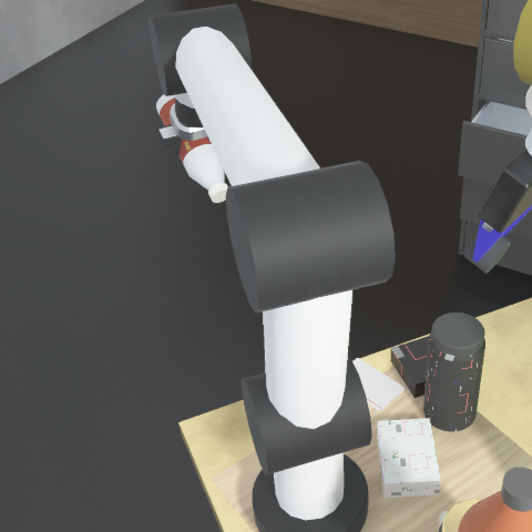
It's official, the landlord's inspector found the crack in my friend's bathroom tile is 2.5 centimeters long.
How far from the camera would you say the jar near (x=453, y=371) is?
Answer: 100.7 centimeters
